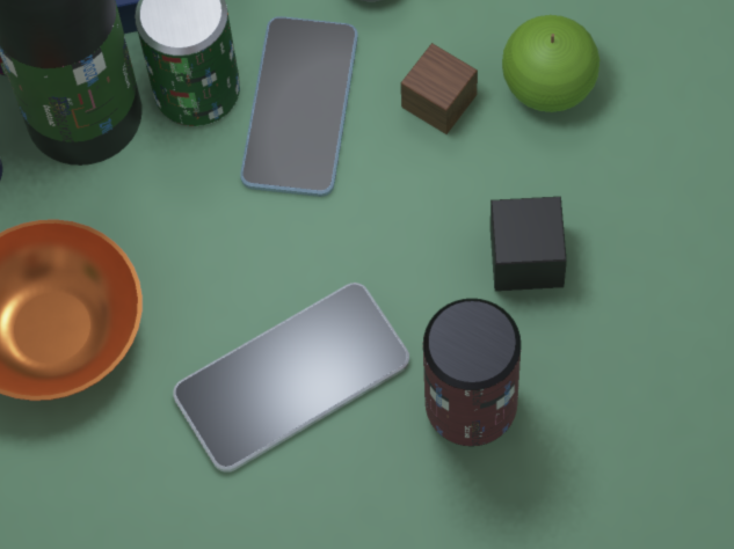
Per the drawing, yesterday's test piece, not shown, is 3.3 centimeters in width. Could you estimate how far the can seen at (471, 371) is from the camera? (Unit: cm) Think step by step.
True span ≈ 6.3 cm
Opposite edges: (423, 371), (518, 371)
Span in pixels = 518 - 423 = 95 px
Focal length ≈ 2420 px
Distance from the camera = focal length · true span / span in pixels = 2420 · 6.3 / 95 = 160.5 cm
